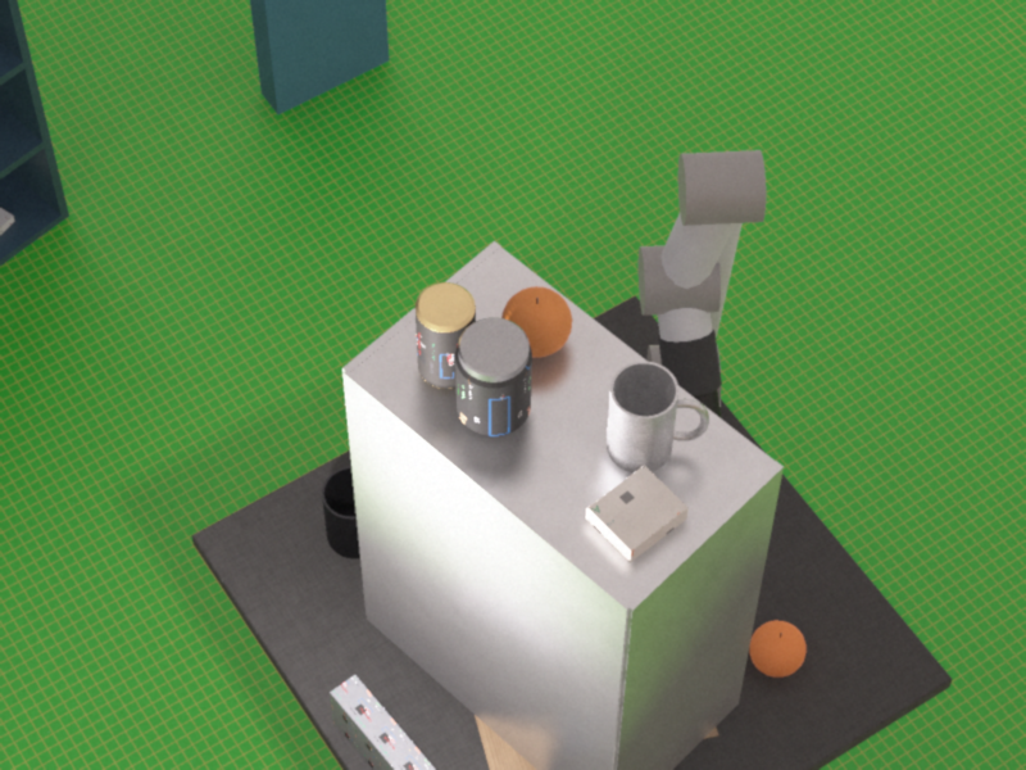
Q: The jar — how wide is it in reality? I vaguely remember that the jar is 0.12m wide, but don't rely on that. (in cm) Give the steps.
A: Depth ≈ 266.3 cm
Endpoints: (455, 376), (531, 376)
Size in the image = 531 − 455 = 76 px
Focal length ≈ 2460 px
Actual size = depth × size in the image ÷ focal length = 266.3 × 76 ÷ 2460 = 8.2 cm
